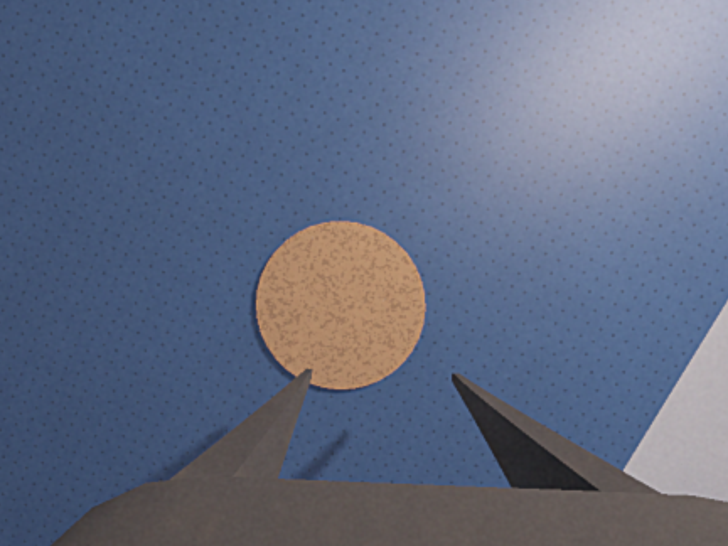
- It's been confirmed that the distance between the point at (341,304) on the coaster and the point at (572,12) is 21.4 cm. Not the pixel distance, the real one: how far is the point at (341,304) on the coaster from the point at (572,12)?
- 21.4 cm
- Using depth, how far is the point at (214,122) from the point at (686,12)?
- 27.9 cm
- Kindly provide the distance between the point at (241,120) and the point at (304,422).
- 19.4 cm
